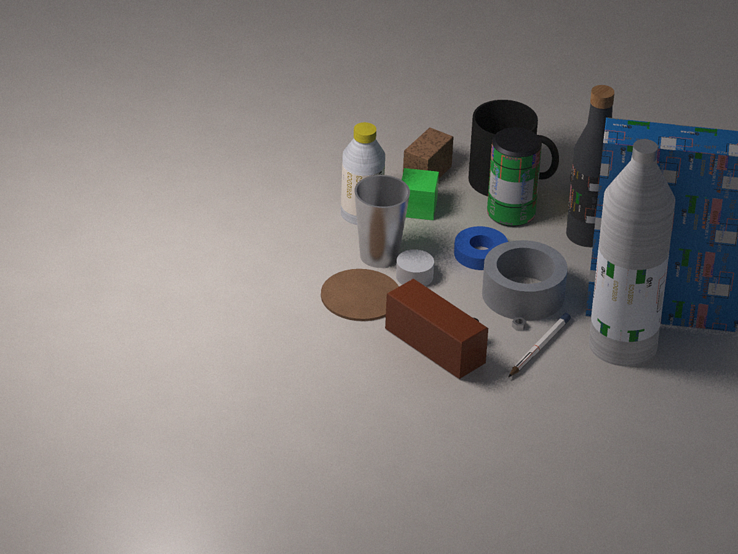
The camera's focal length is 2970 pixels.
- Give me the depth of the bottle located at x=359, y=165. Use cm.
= 392
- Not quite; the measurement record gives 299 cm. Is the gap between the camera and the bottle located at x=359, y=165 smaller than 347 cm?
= yep
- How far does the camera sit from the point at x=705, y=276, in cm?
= 288
